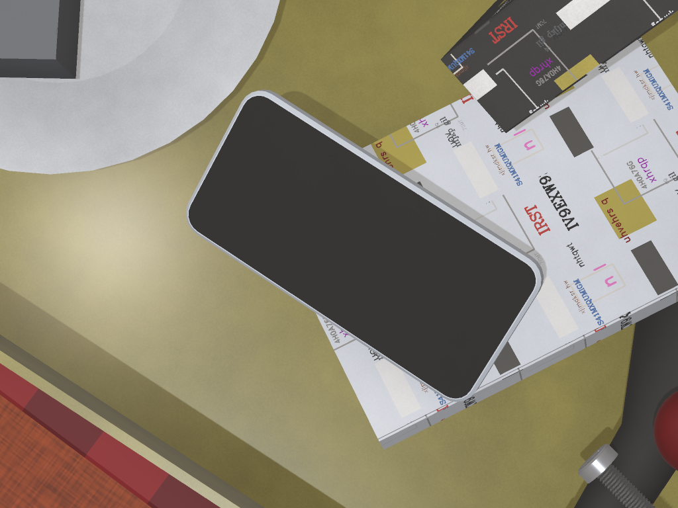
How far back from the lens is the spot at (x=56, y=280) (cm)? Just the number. 79.3
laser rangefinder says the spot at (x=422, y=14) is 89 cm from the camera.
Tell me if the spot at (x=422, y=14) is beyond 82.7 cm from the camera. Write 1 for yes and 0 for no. 1
